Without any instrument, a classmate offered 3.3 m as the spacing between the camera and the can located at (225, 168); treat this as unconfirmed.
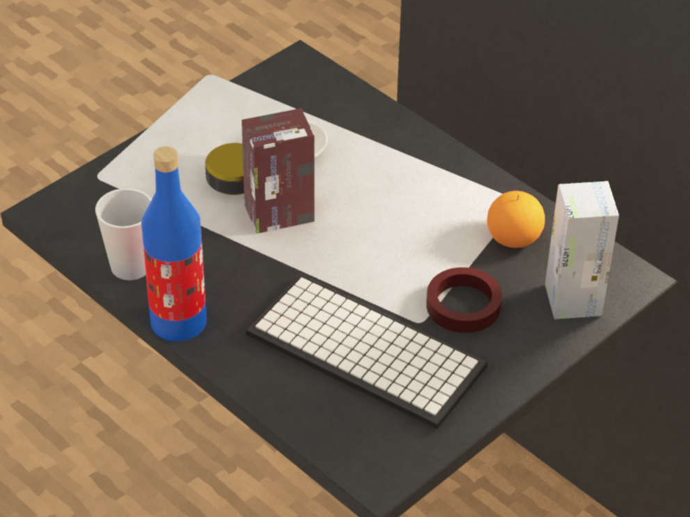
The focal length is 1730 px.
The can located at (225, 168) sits 2.5 m from the camera.
